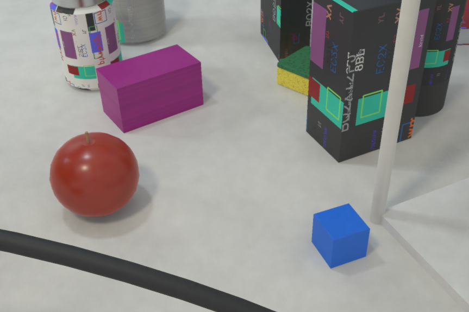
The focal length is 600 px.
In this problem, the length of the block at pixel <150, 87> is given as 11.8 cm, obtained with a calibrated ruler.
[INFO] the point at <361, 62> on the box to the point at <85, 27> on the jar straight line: 32.7 cm.
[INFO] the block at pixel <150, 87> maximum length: 11.8 cm.
